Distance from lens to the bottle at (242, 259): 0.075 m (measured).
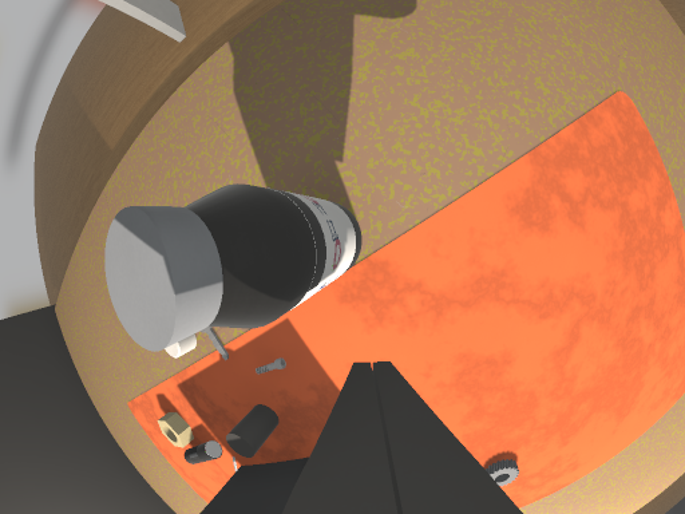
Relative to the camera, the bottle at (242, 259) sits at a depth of 0.075 m.
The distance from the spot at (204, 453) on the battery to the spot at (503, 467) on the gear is 0.37 m.
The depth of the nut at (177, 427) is 0.285 m.
